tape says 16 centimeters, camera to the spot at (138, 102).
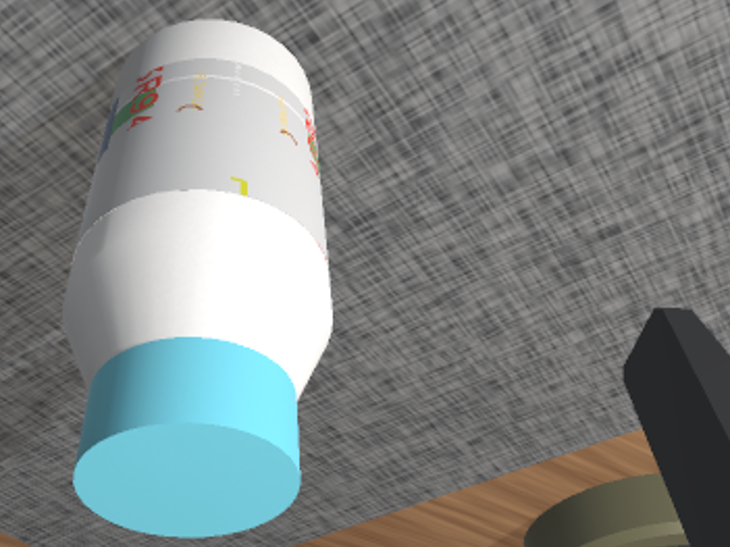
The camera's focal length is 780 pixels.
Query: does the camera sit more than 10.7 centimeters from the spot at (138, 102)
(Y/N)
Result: Y
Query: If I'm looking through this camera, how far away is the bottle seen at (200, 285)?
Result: 12.7 centimeters
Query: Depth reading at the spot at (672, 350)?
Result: 12.2 centimeters
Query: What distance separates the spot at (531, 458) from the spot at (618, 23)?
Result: 20.4 centimeters
